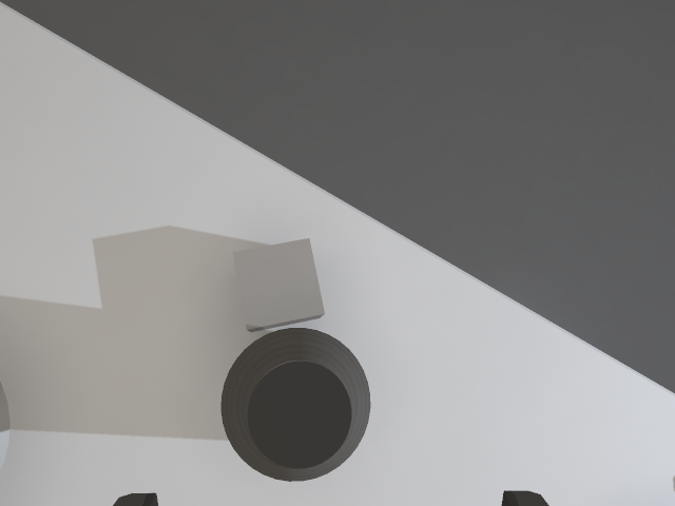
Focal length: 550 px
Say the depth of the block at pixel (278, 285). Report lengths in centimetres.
24.5 centimetres.
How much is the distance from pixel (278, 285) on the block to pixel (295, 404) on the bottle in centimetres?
9.2 centimetres.
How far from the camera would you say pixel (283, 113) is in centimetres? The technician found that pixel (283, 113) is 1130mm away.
113 centimetres.
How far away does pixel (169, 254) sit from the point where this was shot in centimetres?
27.7 centimetres.
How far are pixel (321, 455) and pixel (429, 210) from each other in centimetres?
99.7 centimetres.
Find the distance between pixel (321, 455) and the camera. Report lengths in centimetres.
15.8 centimetres.
